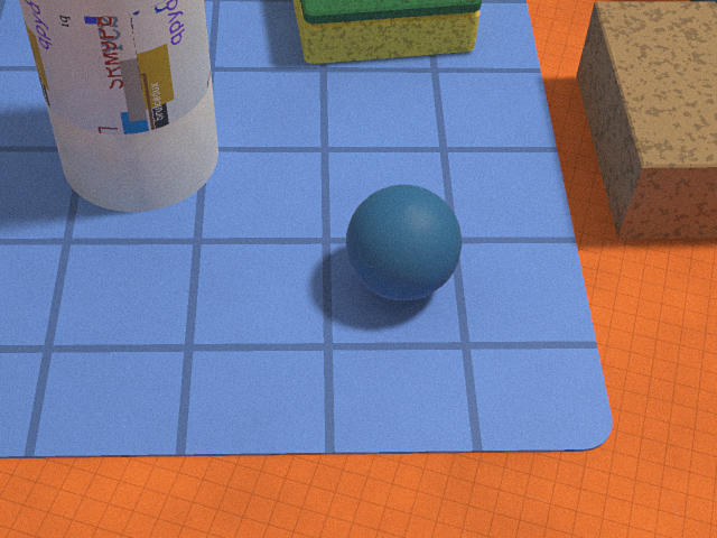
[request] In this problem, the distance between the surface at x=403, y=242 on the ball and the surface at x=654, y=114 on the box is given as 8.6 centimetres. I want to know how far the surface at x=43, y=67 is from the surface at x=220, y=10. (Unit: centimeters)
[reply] Straight line: 10.5 cm.
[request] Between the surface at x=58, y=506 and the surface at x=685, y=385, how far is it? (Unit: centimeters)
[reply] It comes to 16.2 cm.
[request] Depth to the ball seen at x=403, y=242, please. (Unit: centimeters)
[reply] The camera is 27.5 cm from the ball seen at x=403, y=242.
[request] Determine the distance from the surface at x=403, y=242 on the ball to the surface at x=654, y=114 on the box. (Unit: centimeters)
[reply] 8.6 cm
